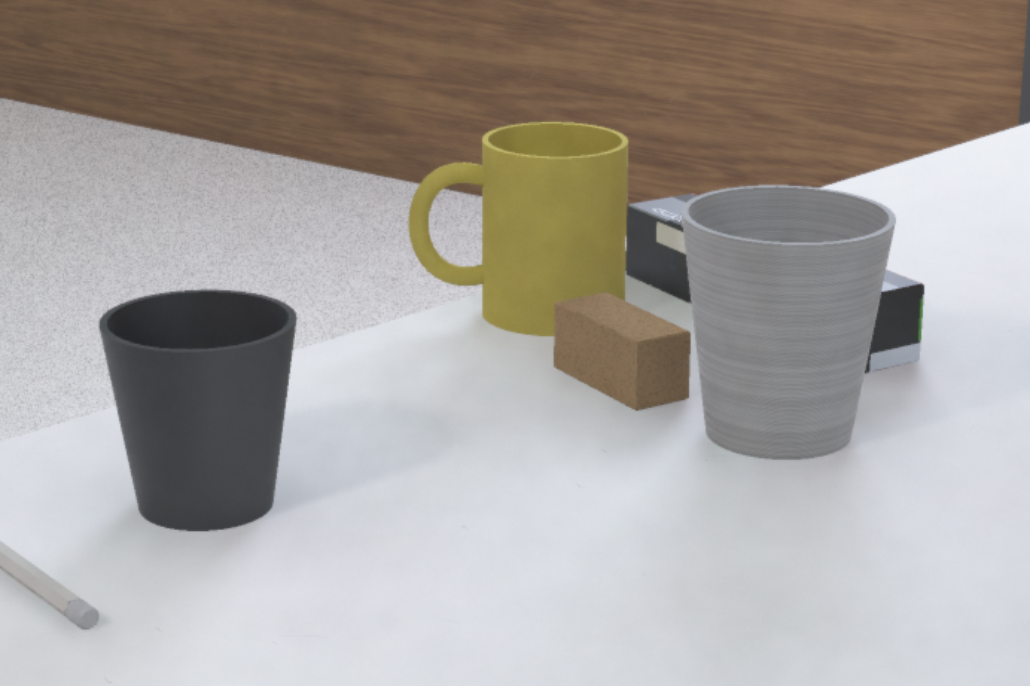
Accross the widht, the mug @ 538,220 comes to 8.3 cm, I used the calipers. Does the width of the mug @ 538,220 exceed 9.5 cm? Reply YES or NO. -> NO
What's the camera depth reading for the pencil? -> 67.7 cm
